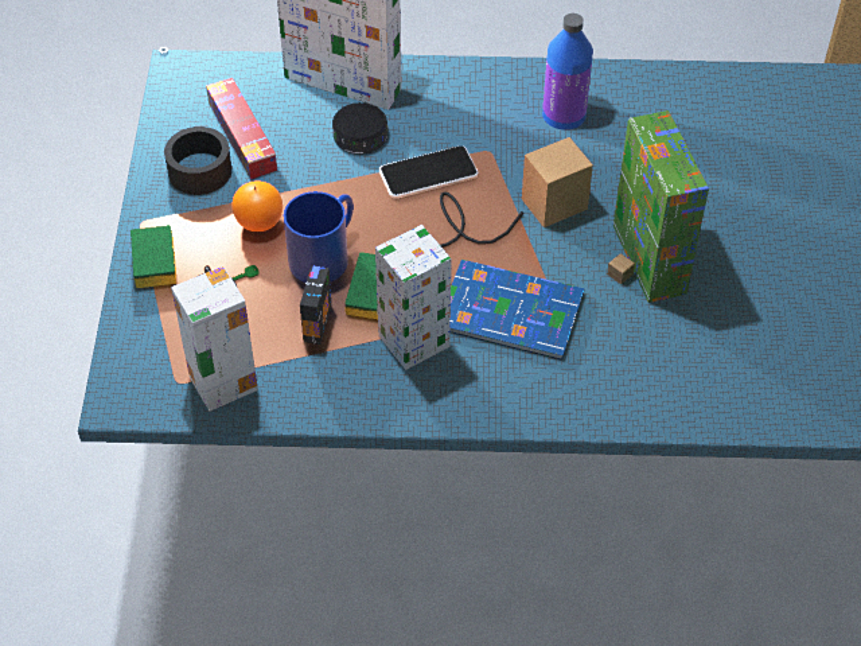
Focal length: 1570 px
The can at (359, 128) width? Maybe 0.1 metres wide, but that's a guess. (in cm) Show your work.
Depth ≈ 241.4 cm
Edges: (332, 127), (386, 127)
Span in the image = 386 - 332 = 54 px
Actual span = depth × span in the image / focal length = 241.4 × 54 / 1570 = 8.3 cm
